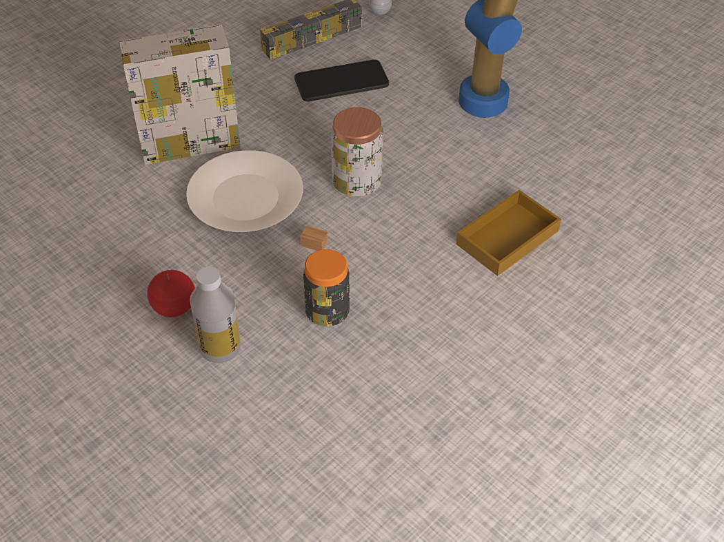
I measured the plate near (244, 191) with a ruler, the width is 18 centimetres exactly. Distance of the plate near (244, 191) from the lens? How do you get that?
Physical size ≈ 18.0 cm (as stated)
Edge pixels: (187, 191), (302, 191)
Size in pixels = 302 − 187 = 115 px
Focal length ≈ 980 px
Distance = focal length × physical size ÷ size in pixels = 980 × 18.0 ÷ 115 = 153.4 cm
